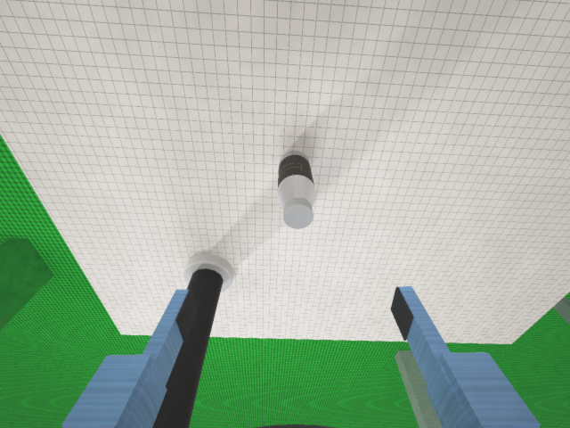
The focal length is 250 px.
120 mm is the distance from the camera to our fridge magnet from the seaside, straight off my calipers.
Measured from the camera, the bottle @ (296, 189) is 257 mm away.
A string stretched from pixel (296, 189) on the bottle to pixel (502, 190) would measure 334 mm.
